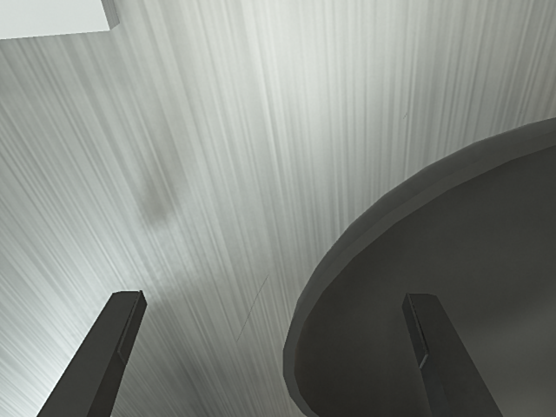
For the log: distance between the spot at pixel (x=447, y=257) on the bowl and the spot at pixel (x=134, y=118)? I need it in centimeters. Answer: 9.9 cm
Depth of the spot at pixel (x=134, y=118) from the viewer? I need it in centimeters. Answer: 8.6 cm
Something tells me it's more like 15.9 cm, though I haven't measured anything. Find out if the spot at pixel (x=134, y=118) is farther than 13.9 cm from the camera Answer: No
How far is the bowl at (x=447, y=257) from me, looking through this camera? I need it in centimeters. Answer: 11.7 cm
